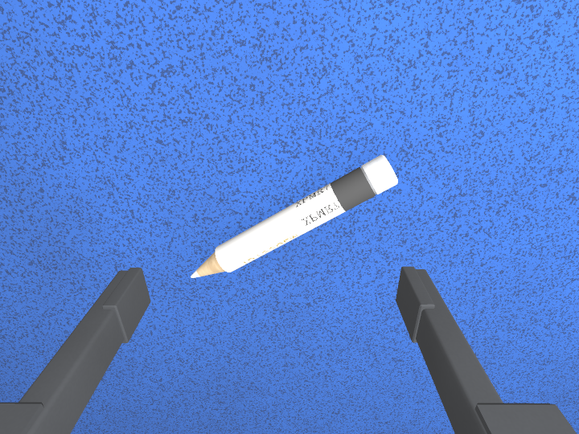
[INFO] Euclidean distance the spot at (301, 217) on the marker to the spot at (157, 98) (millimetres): 88
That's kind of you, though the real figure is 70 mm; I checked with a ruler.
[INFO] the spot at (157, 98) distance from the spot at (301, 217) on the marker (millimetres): 70
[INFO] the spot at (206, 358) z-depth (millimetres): 192
